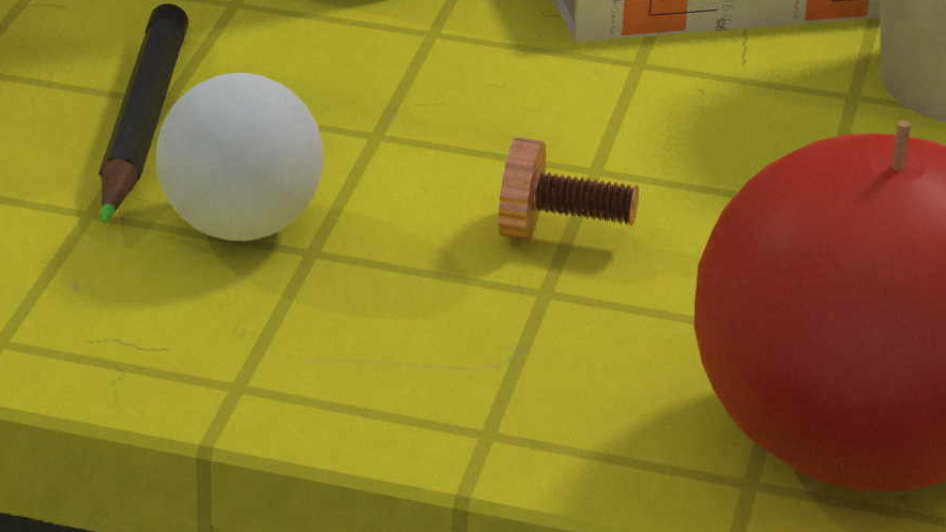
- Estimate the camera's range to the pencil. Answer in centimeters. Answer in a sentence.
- The camera sees the pencil at a depth of 69 centimetres.
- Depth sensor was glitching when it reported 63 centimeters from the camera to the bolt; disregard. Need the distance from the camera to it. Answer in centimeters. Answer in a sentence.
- The camera depth at the bolt is 64.7 centimetres.
